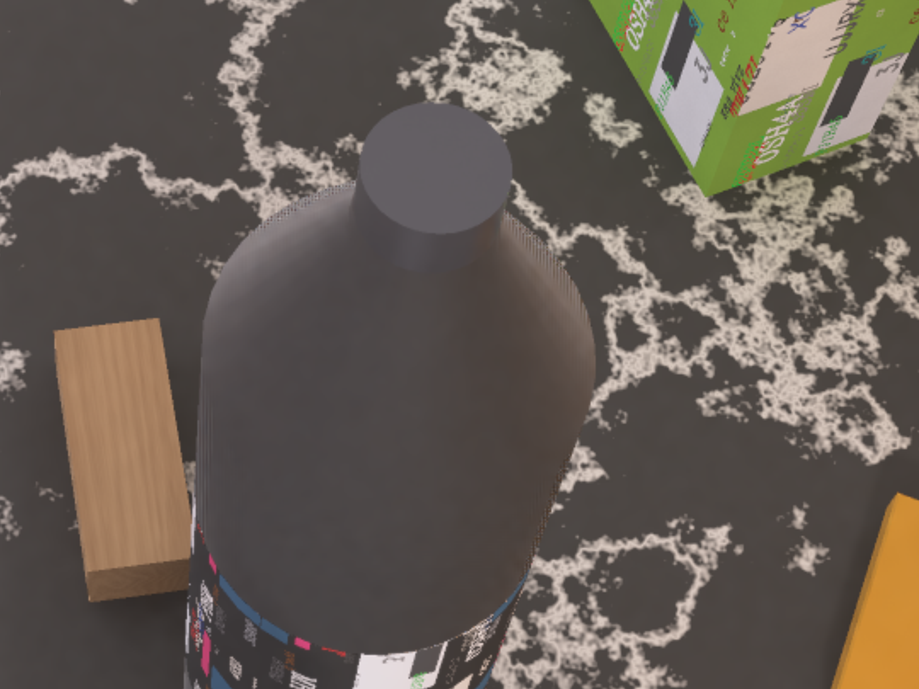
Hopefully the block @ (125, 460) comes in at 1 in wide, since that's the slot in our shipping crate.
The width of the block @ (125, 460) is 1.3 in.
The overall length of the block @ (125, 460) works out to 3.4 in.
